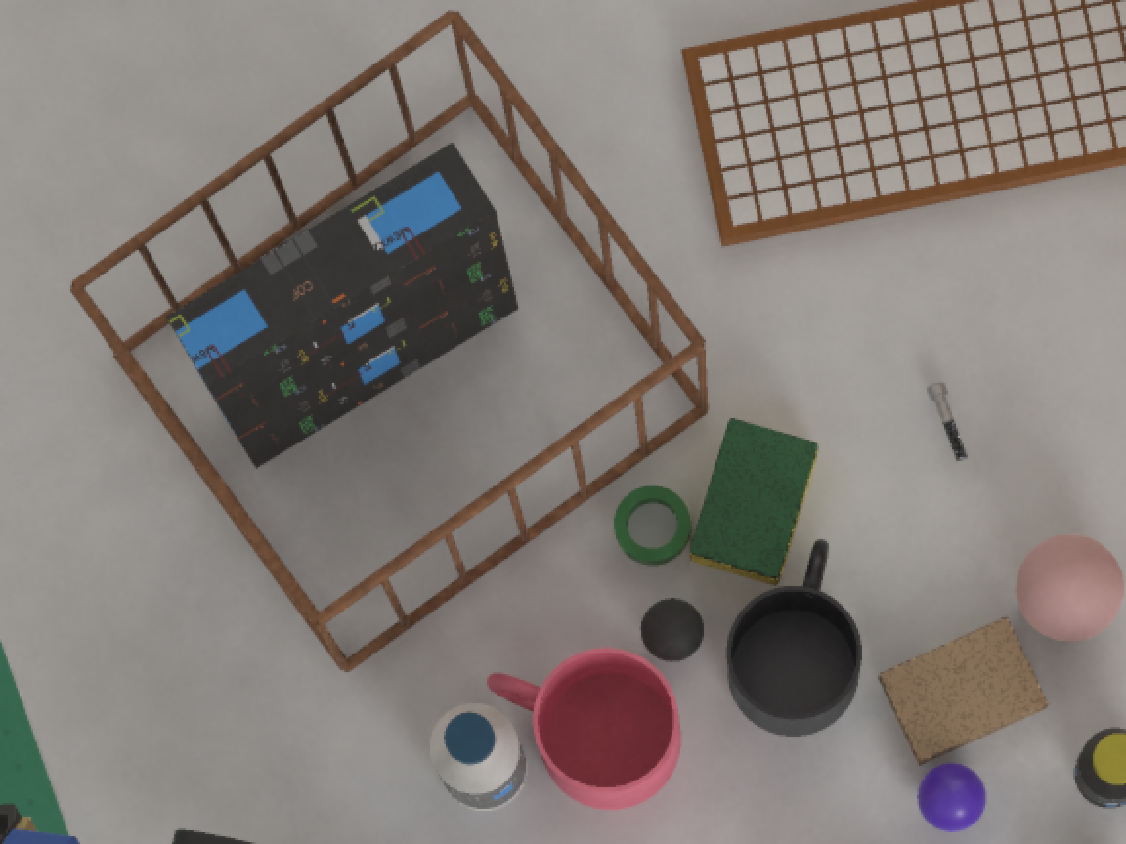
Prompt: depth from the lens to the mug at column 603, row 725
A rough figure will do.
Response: Approximately 320 centimetres.

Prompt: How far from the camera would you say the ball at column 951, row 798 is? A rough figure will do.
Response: 314 centimetres.

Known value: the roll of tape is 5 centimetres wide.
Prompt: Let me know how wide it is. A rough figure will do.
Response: 5 centimetres

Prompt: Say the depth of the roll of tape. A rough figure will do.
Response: The depth is 344 centimetres.

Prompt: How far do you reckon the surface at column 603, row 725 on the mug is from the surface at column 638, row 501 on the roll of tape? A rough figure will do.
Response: It comes to 15 centimetres.

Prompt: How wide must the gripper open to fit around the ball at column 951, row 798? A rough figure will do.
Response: 5 centimetres wide.

